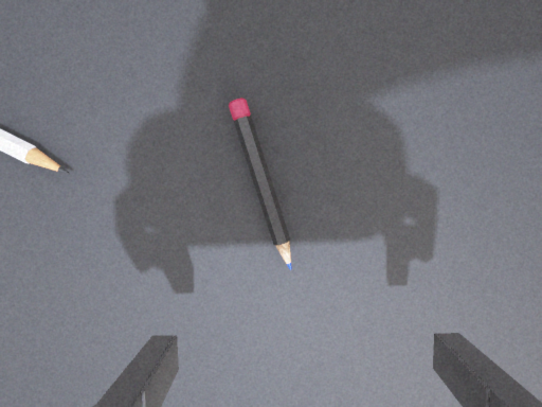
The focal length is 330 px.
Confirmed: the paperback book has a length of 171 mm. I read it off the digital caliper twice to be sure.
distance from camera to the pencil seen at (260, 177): 163 mm
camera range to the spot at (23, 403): 181 mm
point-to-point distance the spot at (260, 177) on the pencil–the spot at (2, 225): 138 mm
